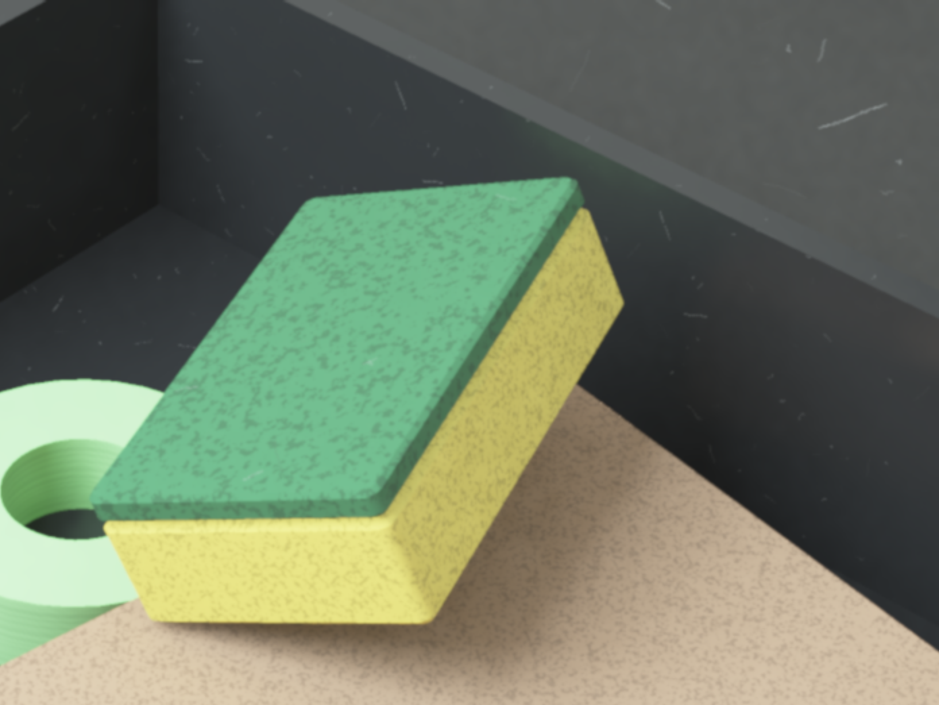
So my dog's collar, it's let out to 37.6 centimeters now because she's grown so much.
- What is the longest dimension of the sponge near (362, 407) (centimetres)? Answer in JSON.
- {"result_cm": 10.7}
